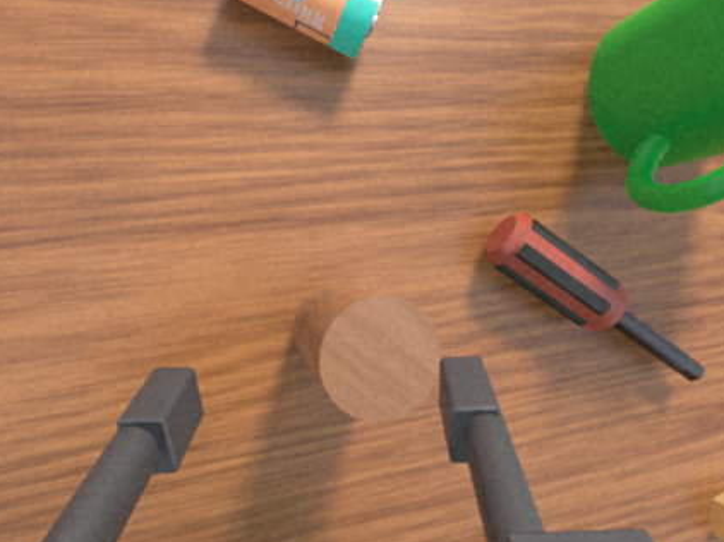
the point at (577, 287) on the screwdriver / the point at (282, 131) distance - 0.126 metres.
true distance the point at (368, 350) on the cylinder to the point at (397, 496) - 0.098 metres.
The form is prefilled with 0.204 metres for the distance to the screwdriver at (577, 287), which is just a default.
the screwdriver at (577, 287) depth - 0.186 metres.
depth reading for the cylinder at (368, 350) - 0.128 metres.
